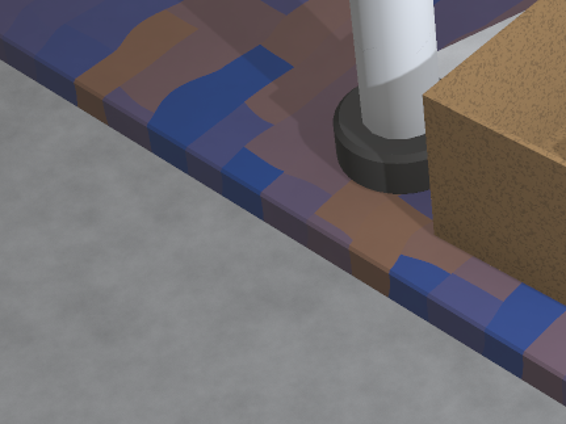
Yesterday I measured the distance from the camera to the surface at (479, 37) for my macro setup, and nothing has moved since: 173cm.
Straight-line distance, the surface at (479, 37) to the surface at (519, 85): 16cm.
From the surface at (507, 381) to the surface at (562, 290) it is 123cm.
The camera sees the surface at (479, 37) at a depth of 173cm.
